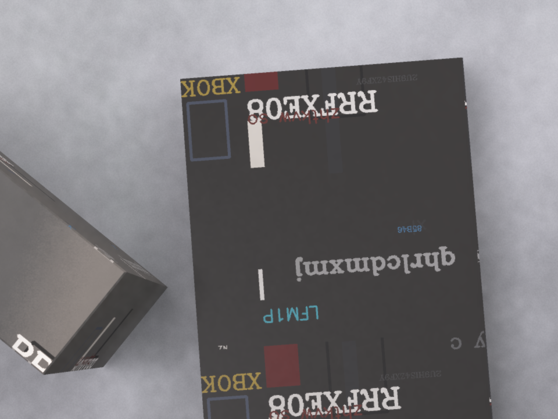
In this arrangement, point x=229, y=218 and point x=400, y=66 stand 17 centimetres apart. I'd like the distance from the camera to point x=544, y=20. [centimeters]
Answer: 130.4 cm
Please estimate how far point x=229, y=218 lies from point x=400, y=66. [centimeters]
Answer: 17 cm
